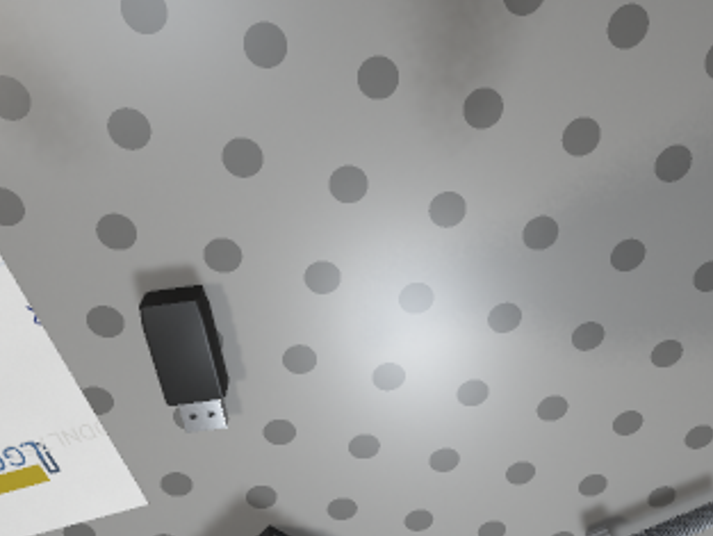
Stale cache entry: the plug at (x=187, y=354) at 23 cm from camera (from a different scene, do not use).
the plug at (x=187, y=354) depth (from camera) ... 18.1 cm
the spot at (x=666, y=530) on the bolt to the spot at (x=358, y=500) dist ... 10.5 cm
